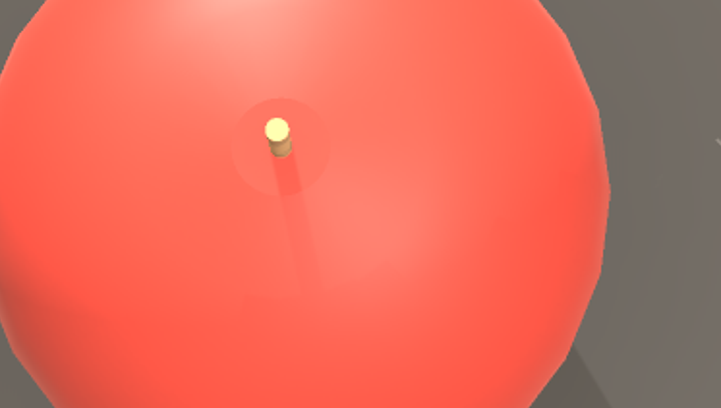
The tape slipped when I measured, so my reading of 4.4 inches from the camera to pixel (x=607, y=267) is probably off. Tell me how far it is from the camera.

About 16.3 inches.

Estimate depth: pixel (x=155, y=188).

About 13.6 inches.

